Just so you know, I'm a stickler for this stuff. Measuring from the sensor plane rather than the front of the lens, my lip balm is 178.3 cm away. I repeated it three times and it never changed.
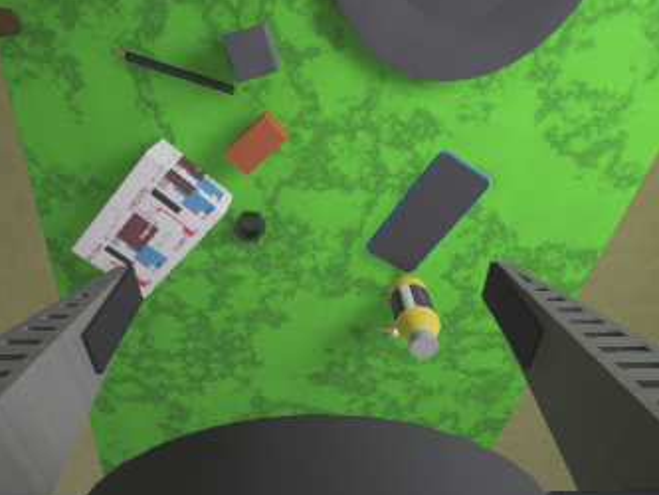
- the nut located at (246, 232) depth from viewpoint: 45.7 cm
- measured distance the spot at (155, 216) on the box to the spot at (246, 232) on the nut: 10.2 cm
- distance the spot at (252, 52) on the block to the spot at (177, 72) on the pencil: 8.6 cm
